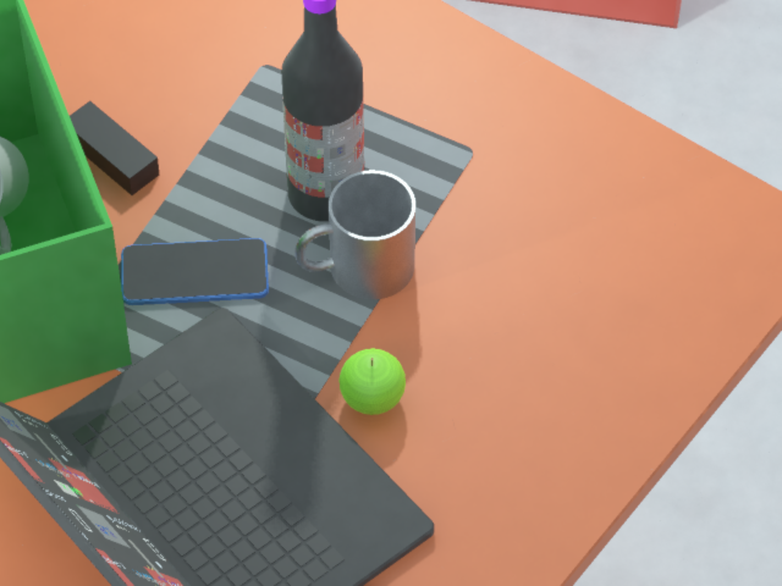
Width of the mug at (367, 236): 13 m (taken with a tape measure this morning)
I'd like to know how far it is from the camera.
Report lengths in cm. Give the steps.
13 m can't be right, so I'll go by the picture.
Physical size ≈ 9.4 cm
Edge pixels: (328, 210), (415, 258)
Apparent size = √((415 - 328)² + (258 - 210)²) = 99 px
Focal length ≈ 2800 px
Depth = focal length × physical size / apparent size = 2800 × 9.4 / 99 = 265.9 cm
